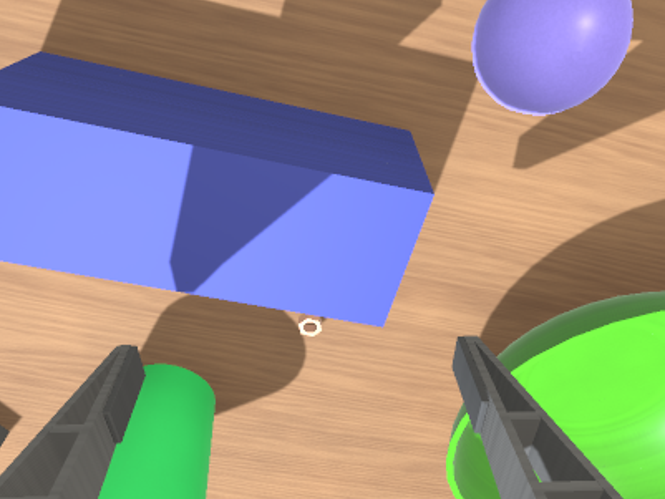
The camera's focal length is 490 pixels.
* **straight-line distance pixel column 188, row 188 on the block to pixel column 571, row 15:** 10.4 cm
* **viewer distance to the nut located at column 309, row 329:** 22.2 cm
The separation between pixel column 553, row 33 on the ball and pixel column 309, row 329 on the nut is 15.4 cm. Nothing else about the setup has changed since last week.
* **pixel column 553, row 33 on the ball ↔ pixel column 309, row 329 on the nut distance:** 15.4 cm
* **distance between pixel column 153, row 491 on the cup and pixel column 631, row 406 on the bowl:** 23.9 cm
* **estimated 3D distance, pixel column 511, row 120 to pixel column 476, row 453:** 16.6 cm
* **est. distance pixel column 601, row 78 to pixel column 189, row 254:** 12.6 cm
